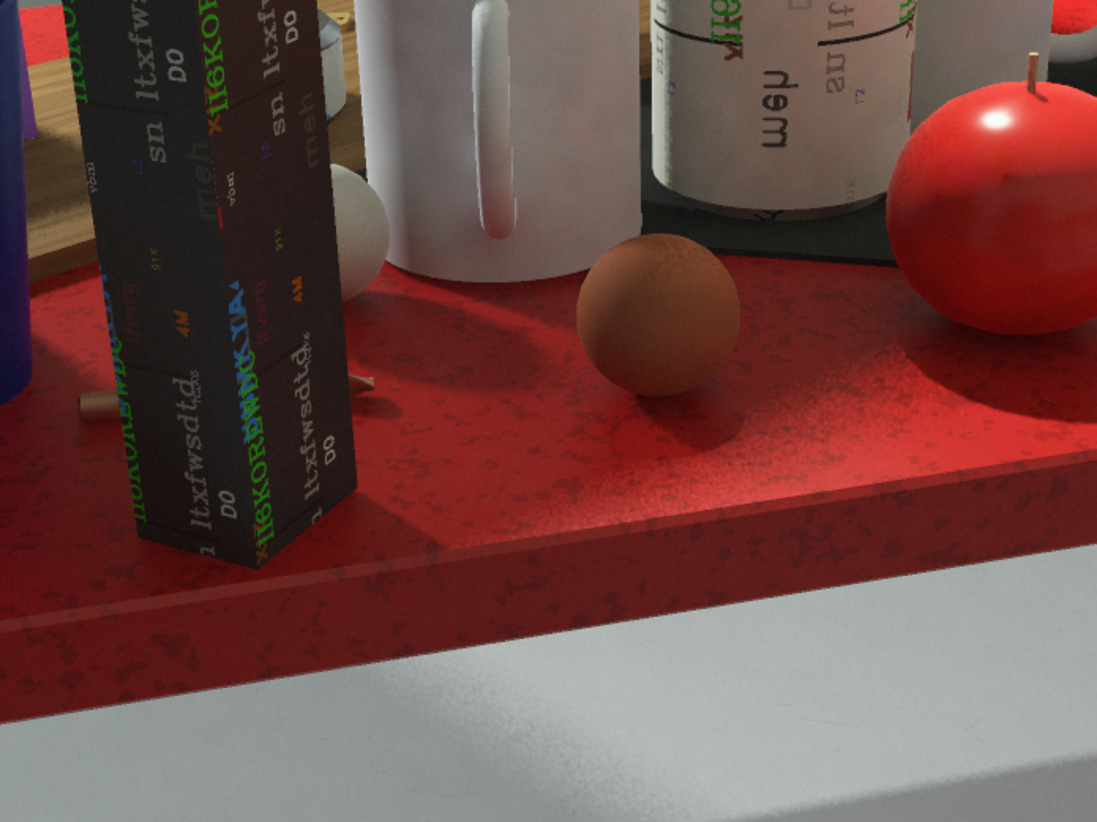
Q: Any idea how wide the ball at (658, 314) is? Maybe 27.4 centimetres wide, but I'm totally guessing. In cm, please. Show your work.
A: Distance ≈ 51.4 cm
Opposite edges: (576, 314), (739, 314)
Span in the image = 739 - 576 = 163 px
Focal length ≈ 1990 px
Real span = distance * span in the image / focal length = 51.4 * 163 / 1990 = 4.2 cm
